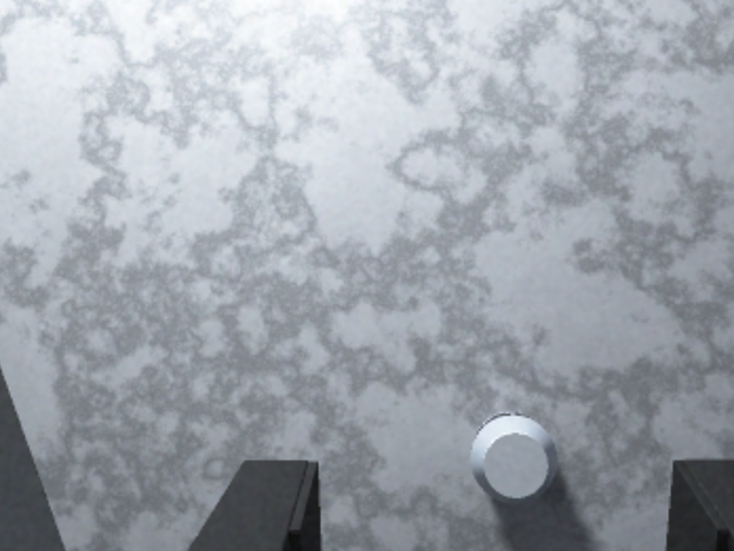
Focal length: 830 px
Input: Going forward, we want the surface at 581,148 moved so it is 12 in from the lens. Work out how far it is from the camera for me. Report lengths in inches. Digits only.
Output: 19.8
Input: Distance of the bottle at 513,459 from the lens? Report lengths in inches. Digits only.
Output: 15.1
